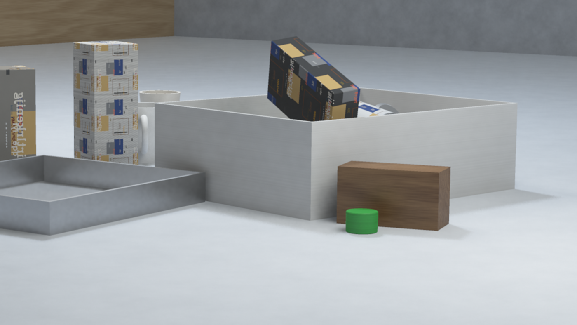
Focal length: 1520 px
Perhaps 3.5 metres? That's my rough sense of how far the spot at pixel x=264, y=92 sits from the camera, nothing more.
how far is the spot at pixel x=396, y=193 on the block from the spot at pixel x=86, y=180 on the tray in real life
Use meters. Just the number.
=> 0.49
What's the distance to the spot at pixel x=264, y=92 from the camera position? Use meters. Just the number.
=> 3.54
